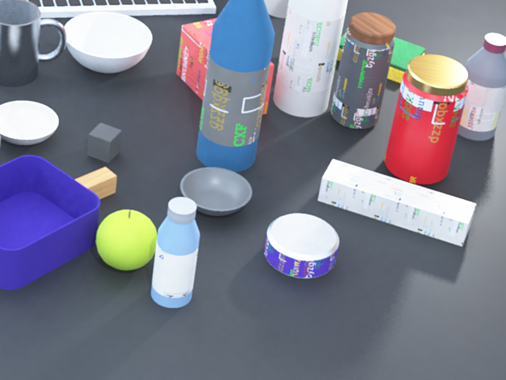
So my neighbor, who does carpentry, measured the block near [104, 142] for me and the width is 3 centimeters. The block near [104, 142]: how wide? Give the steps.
Actual size ≈ 3.0 cm (your figure)
Answer: 3.0 cm
